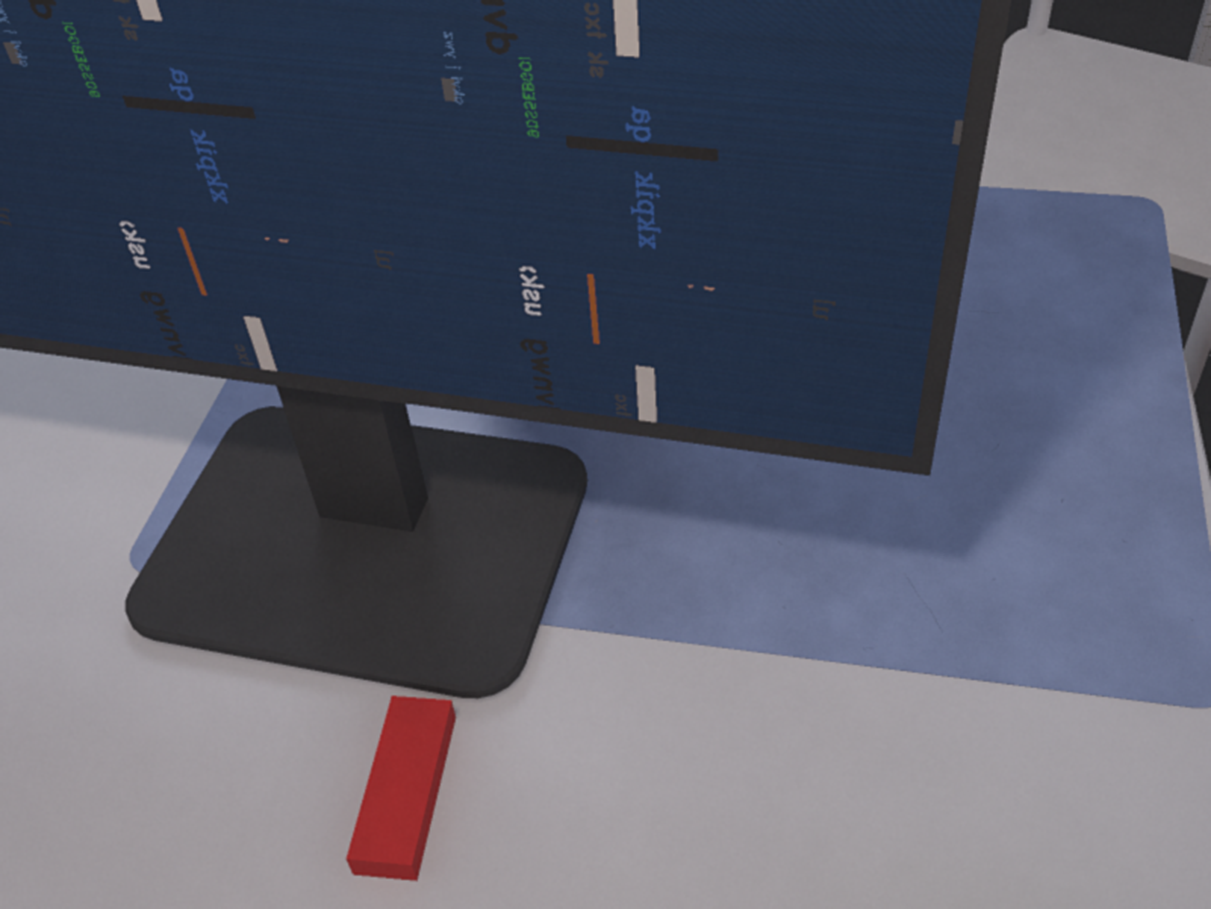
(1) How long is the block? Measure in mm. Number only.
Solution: 86
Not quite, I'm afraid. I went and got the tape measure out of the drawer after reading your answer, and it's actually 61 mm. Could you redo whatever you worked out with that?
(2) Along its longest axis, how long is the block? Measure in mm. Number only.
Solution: 61
